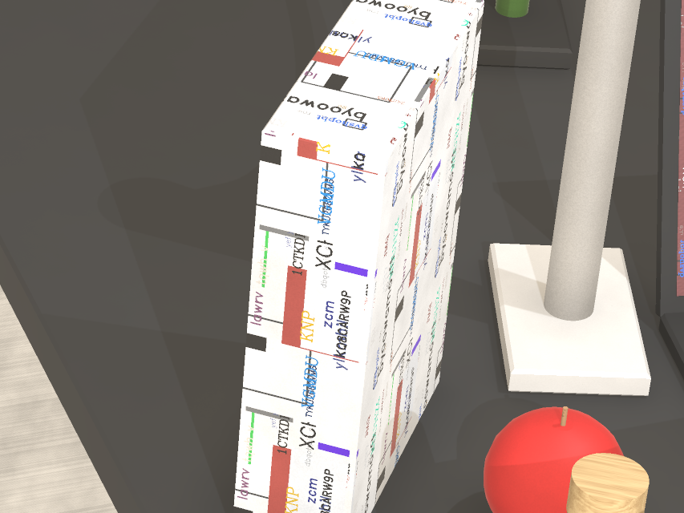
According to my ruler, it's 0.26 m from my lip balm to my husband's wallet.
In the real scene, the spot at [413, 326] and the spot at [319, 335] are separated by 0.1 m, point to point.
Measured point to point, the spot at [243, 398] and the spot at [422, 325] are 0.12 m apart.
